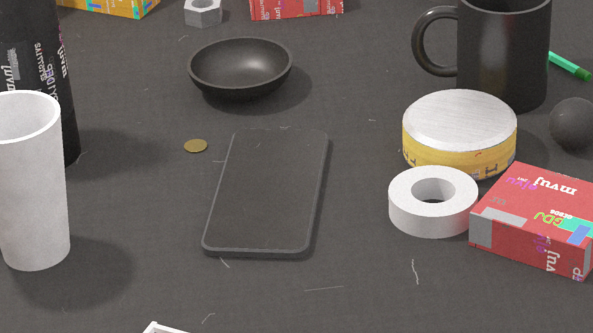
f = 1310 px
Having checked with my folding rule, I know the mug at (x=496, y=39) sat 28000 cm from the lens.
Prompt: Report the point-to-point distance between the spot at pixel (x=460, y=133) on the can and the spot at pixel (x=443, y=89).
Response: around 12.7 cm

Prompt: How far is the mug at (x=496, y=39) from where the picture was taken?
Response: About 100.3 cm, going by the photo. Is 28000 cm a typo?

